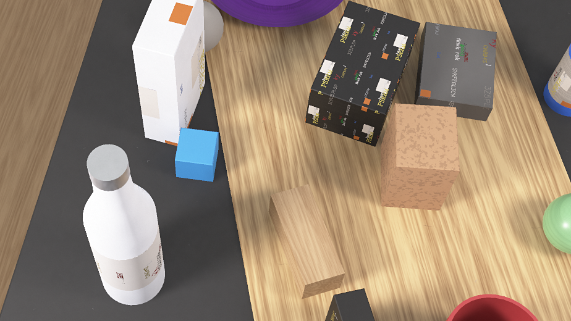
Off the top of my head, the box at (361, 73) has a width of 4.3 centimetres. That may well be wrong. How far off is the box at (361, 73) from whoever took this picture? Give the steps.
Actual span: about 7.6 cm
Edge pixels: (324, 58), (398, 86)
Span in the image = sqrt((398 - 324)^2 + (86 - 58)^2) = 79 px
Focal length: about 900 px
Depth = focal length * actual span / span in the image = 900 * 7.6 / 79 = 86.6 cm
